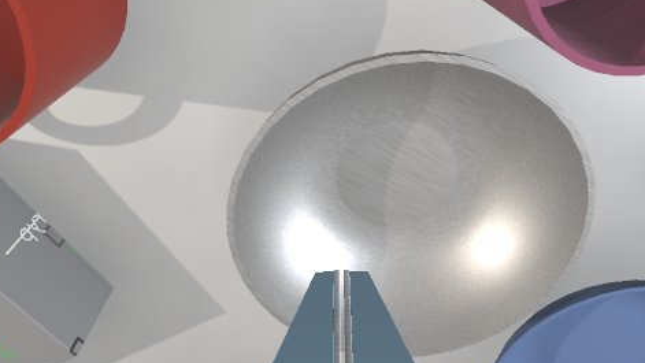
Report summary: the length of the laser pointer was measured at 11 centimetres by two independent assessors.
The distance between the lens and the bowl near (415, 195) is 26.5 centimetres.
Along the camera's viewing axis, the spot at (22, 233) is 26.3 centimetres out.
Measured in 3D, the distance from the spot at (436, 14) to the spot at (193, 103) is 12.2 centimetres.
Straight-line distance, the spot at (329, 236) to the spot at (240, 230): 6.3 centimetres.
